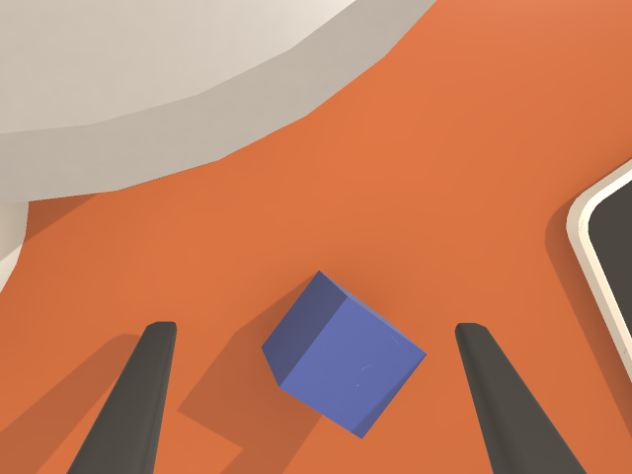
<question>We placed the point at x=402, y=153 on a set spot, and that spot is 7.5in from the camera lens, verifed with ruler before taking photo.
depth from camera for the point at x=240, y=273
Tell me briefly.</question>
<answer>Depth: 7.2in.</answer>
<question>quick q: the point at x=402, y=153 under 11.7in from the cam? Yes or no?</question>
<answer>Yes.</answer>
